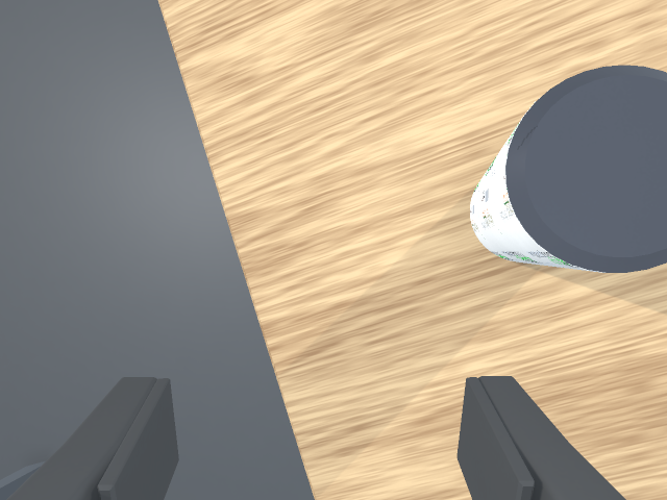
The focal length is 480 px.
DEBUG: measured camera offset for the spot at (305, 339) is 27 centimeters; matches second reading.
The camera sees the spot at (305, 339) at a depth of 27 centimeters.
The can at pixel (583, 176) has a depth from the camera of 12 centimeters.
